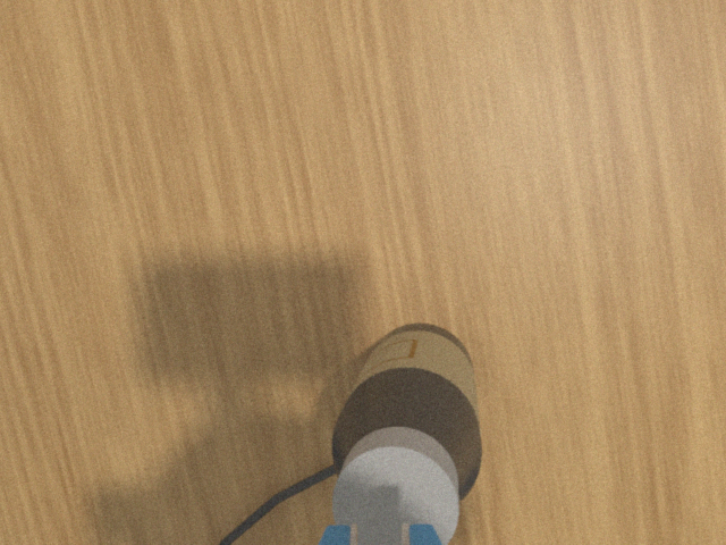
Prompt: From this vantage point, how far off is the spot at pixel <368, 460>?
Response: 0.152 m

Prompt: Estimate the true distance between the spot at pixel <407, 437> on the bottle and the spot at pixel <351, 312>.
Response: 0.109 m

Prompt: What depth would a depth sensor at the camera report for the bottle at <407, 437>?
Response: 0.156 m

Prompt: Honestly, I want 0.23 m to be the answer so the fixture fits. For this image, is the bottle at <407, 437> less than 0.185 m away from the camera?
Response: yes

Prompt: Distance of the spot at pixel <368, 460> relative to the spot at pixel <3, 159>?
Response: 0.216 m

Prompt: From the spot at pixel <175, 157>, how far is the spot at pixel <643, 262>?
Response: 0.189 m

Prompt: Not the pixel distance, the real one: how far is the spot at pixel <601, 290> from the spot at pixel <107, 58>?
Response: 0.217 m

